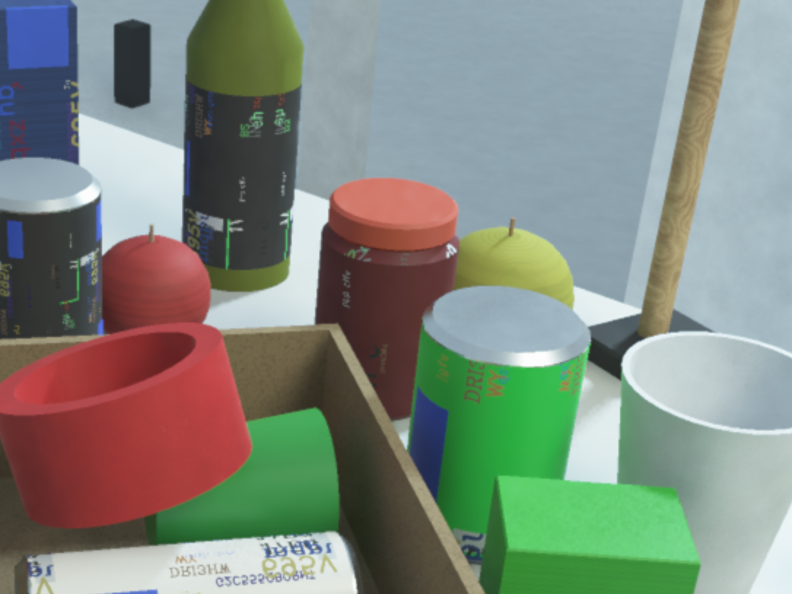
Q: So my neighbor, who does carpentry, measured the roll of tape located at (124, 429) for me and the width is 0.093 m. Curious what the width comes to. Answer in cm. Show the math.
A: Real size ~ 9.3 cm (your figure)
There's nothing to calculate: the width is 9.3 cm.
